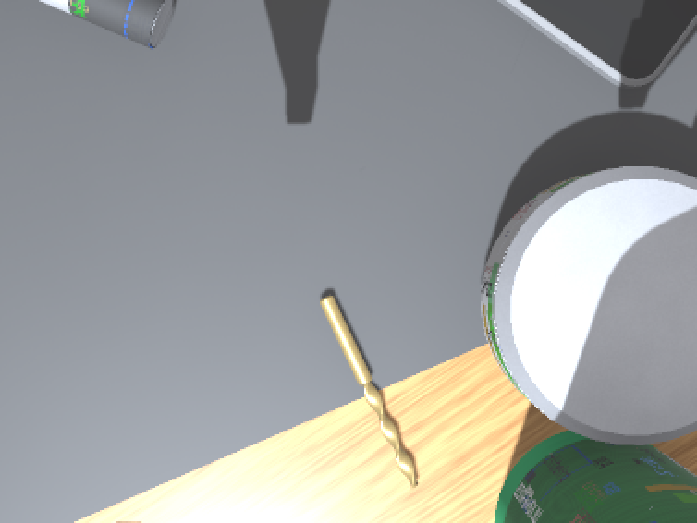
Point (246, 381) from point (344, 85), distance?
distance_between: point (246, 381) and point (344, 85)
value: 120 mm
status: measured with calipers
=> 120 mm
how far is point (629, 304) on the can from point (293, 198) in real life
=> 128 mm
